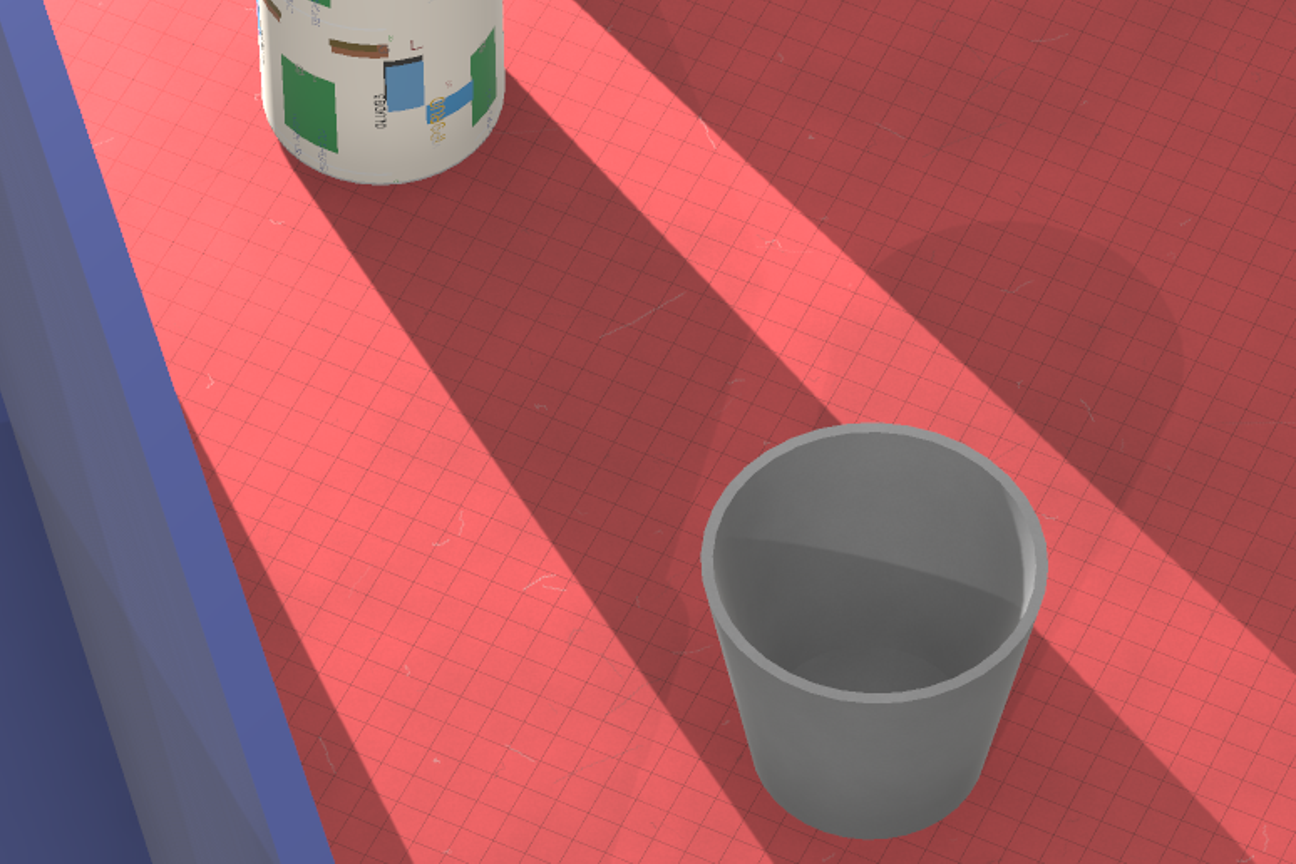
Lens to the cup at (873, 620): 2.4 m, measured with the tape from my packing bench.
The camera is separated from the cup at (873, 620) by 2.4 m.
